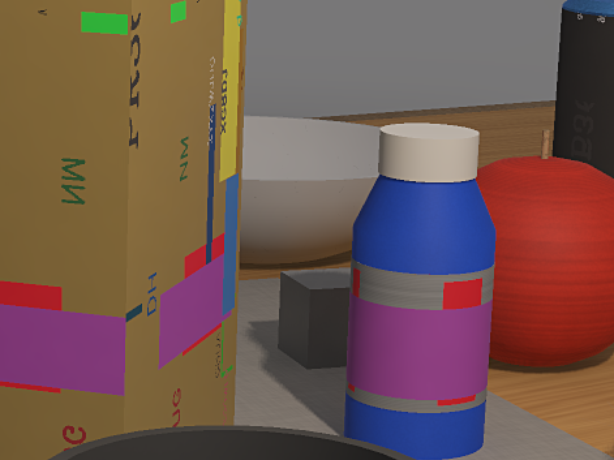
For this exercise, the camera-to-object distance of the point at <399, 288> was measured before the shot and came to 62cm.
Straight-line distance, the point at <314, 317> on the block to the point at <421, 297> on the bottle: 11cm.
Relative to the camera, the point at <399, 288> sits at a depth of 62cm.
